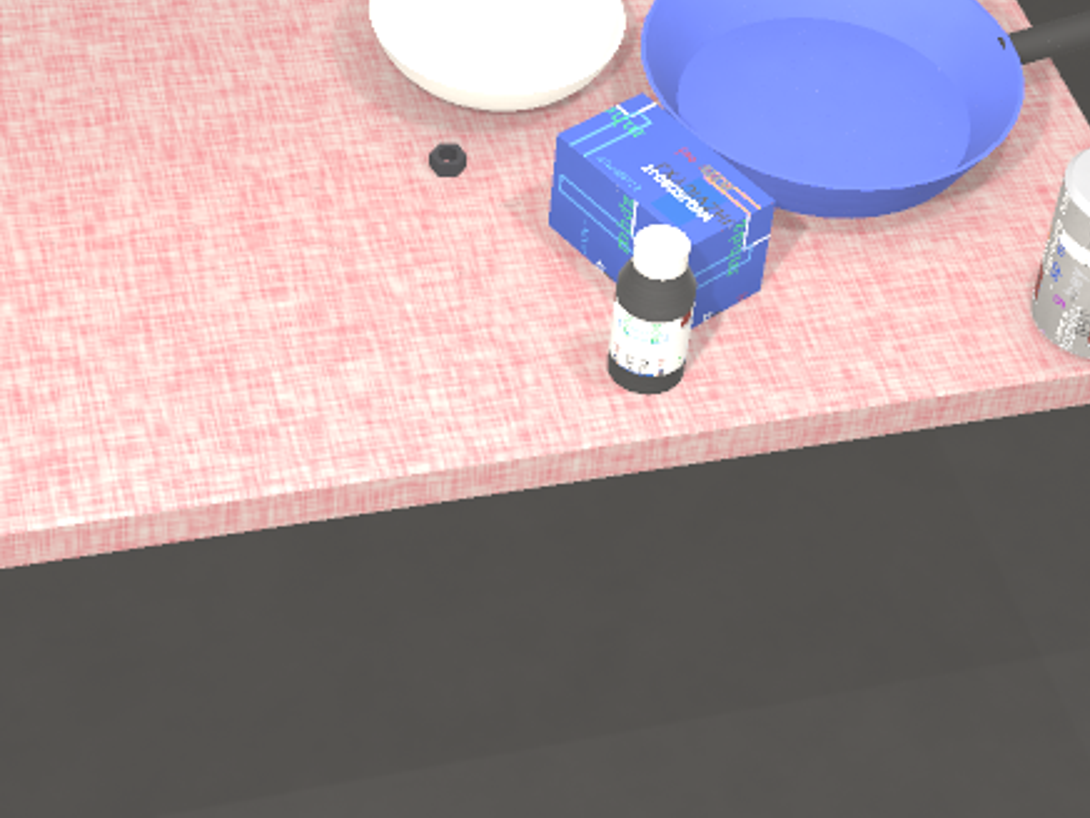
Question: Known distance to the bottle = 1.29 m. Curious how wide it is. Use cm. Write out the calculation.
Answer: Distance = 129.0 cm (your figure)
Endpoints: (613, 303), (693, 315)
Size in the image = sqrt((693 - 613)^2 + (315 - 303)^2) = 81 px
Focal length ≈ 2860 px
Actual size = distance * size in the image / focal length = 129.0 * 81 / 2860 = 3.7 cm
